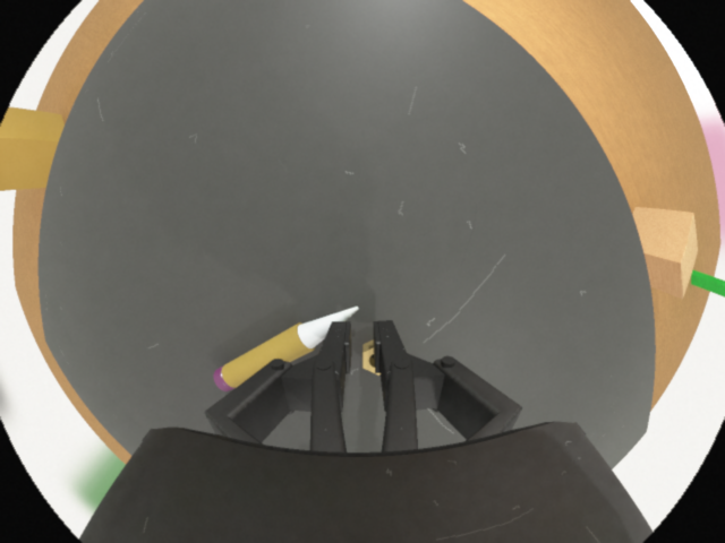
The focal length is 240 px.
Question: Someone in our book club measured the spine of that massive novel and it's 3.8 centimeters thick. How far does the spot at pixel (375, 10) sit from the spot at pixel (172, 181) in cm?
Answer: approx 15.3 centimeters

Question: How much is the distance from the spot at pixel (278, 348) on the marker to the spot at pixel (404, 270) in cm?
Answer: I'd say 7.1 centimeters.

